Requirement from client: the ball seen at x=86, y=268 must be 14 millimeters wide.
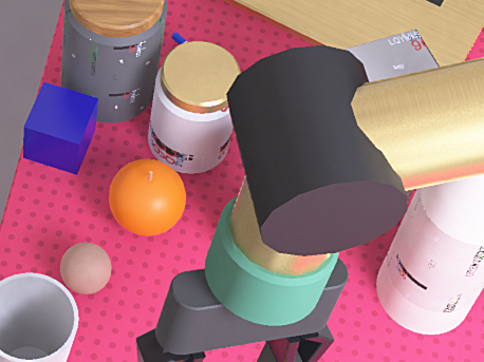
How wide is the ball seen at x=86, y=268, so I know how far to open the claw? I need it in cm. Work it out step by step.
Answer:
Distance from the camera: about 108.7 cm
Edges: (60, 268), (111, 268)
Size in pixels = 111 - 60 = 51 px
Focal length: about 1370 px
Actual size = distance from the camera * size in pixels / focal length = 108.7 * 51 / 1370 = 4.0 cm
